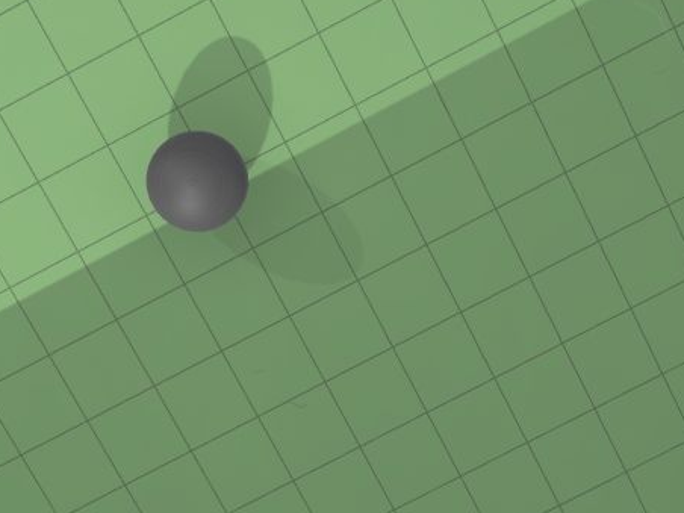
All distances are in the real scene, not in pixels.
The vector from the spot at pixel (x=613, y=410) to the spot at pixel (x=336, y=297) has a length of 14 centimetres.
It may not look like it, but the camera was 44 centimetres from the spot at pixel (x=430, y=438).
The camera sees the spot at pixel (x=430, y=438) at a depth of 44 centimetres.
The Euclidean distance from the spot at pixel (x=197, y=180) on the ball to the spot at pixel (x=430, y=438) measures 16.4 centimetres.
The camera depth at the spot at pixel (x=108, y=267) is 42.4 centimetres.
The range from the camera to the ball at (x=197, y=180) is 37.8 centimetres.
